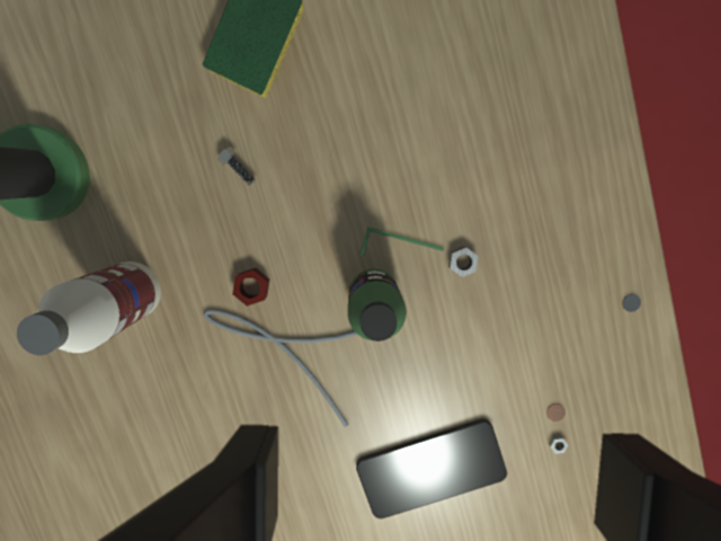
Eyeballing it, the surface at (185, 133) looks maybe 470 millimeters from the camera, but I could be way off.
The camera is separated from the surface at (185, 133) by 507 millimeters.
